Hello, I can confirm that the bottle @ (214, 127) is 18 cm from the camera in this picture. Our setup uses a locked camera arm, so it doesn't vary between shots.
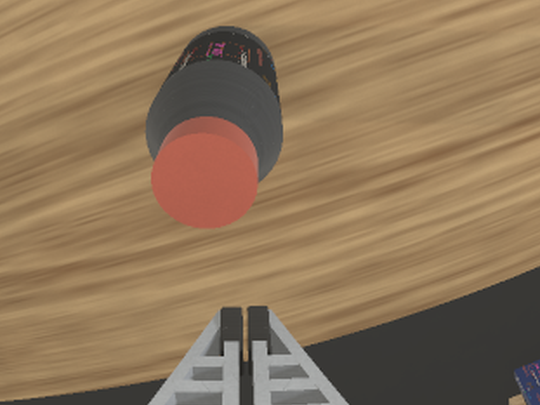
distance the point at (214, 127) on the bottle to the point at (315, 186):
18.1 cm
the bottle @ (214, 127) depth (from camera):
18 cm
